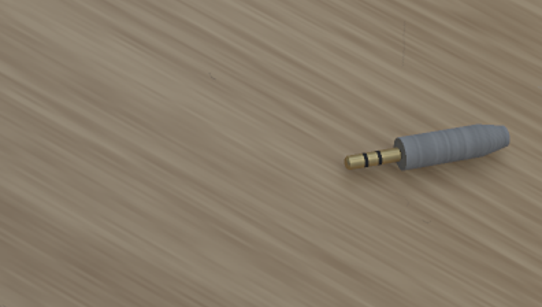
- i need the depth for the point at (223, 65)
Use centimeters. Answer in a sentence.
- It's 26.4 cm away.
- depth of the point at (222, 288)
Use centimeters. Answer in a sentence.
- The camera is 23.9 cm from the point at (222, 288).
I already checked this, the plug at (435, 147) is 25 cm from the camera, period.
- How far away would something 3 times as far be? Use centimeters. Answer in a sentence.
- That comes to 75 cm.
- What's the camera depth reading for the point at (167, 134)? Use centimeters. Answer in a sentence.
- It's 25 cm away.
